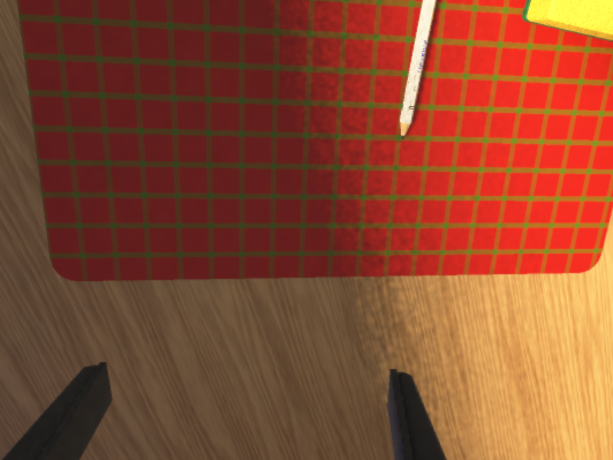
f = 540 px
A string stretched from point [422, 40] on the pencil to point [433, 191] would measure 10.9 centimeters.
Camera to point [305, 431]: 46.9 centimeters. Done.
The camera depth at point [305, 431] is 46.9 centimeters.
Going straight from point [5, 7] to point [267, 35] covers 16 centimeters.
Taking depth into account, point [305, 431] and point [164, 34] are 33.8 centimeters apart.
